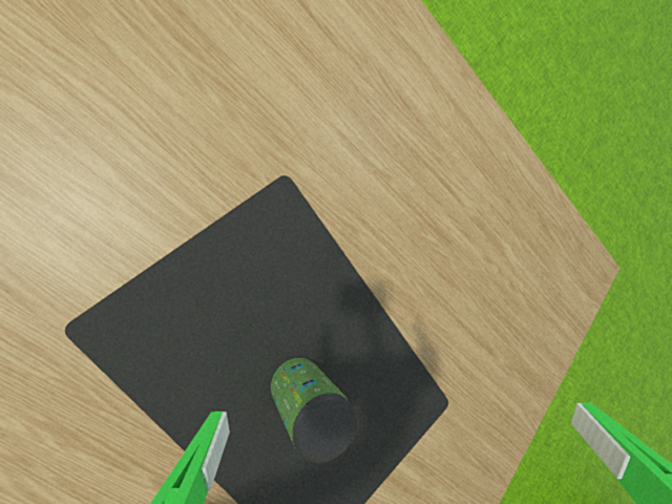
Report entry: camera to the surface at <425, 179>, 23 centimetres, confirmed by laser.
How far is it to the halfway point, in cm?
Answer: 11.5 cm.
